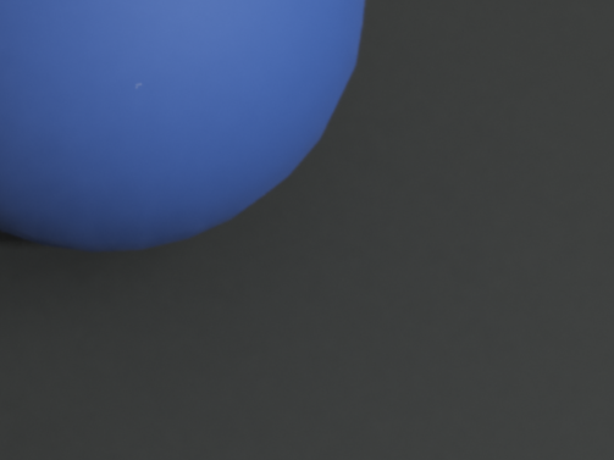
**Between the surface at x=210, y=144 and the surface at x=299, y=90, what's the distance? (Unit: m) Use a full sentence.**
A straight line from the surface at x=210, y=144 to the surface at x=299, y=90 would be 0.013 meters long.

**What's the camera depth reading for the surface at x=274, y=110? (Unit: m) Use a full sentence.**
Measured from the camera, the surface at x=274, y=110 is 0.25 meters away.

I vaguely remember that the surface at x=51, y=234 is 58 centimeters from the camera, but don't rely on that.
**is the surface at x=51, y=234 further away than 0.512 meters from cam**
No.

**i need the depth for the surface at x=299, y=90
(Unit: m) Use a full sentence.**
The surface at x=299, y=90 has a depth from the camera of 0.252 meters.

